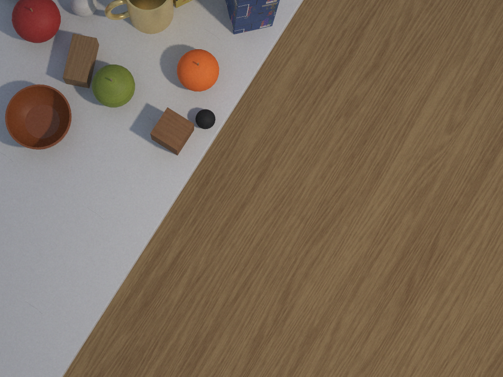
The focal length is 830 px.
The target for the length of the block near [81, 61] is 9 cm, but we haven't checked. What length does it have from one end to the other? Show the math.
Distance from the camera ≈ 132.6 cm
Edge pixels: (75, 85), (86, 36)
Apparent size = √((86 − 75)² + (85 − 36)²) = 50 px
Actual size = distance from the camera × apparent size ÷ focal length = 132.6 × 50 ÷ 830 = 8.0 cm
